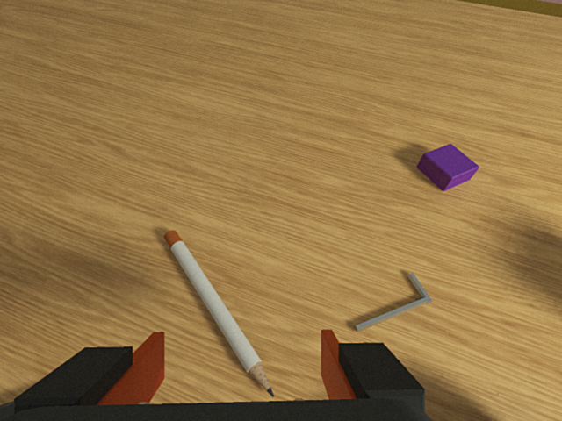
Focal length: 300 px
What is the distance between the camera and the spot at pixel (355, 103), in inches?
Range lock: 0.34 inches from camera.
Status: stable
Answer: That 0.34 inches doesn't fit this picture. I'd estimate 14.2 inches.
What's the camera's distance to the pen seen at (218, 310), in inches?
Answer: Roughly 7.8 inches.
